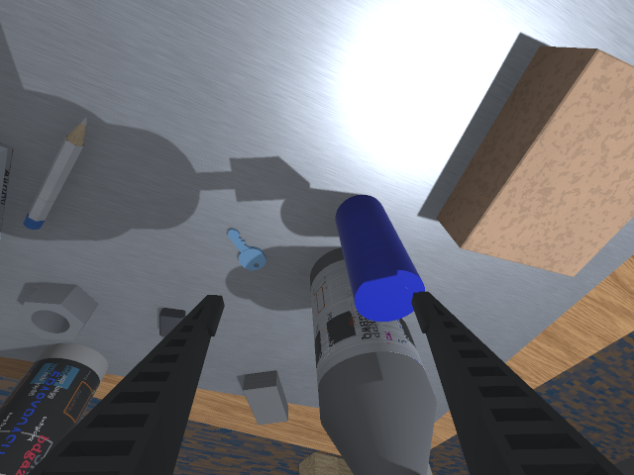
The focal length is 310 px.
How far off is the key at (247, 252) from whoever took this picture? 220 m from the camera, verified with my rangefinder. That 220 m doesn't fit this picture. I'd estimate 223 mm.
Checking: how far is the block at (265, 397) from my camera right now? 301 mm
